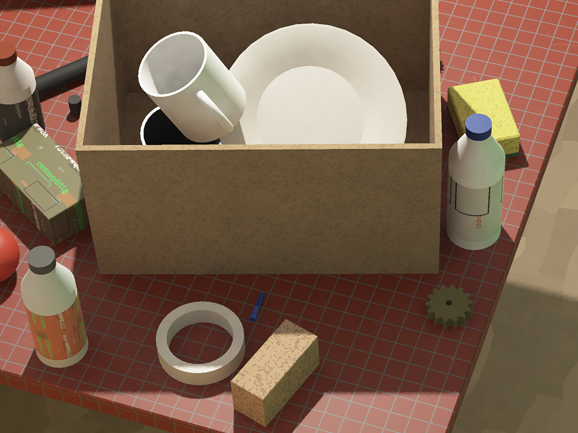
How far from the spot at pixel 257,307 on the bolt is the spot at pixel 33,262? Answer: 0.28 meters
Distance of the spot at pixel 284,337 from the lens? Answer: 2.07 meters
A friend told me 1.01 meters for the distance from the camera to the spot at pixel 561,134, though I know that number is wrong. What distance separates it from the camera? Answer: 3.55 meters
